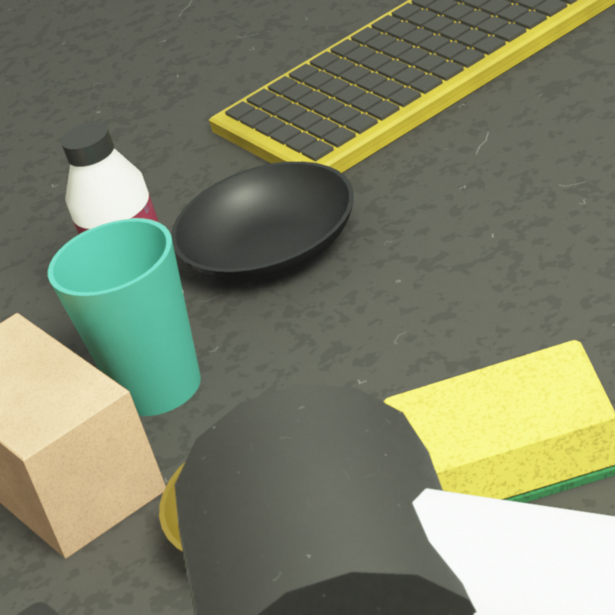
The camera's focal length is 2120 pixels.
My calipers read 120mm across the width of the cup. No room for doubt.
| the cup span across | 120mm. |
